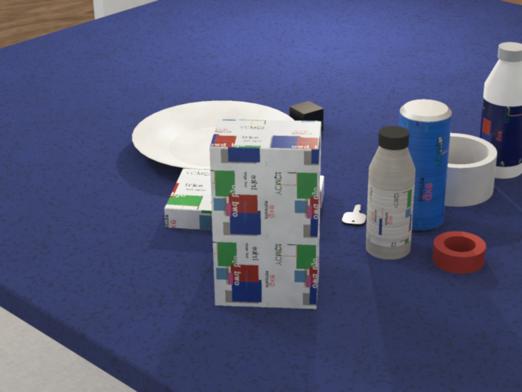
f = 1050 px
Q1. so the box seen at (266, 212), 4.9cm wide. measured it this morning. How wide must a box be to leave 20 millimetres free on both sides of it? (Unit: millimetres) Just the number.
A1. 89

